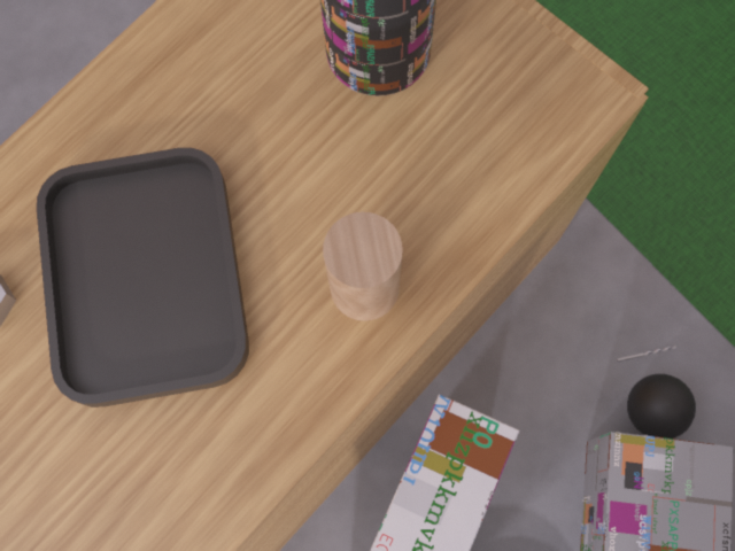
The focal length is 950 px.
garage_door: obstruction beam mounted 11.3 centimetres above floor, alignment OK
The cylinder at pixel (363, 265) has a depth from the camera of 48.6 centimetres.
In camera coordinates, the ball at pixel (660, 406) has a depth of 79.2 centimetres.
